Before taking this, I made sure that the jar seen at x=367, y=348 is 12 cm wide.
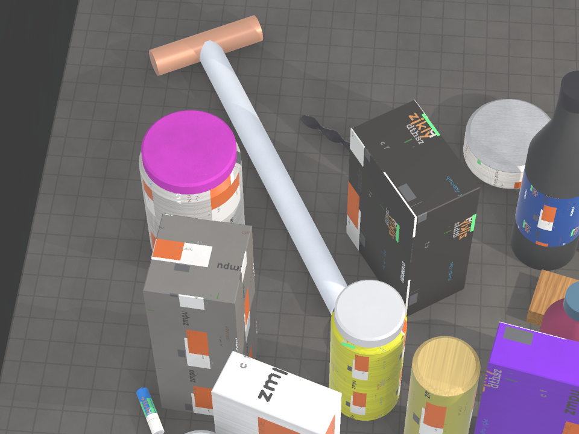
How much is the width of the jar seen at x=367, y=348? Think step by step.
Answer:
Physical span ≈ 12.0 cm (given)
So the width is 12.0 cm.
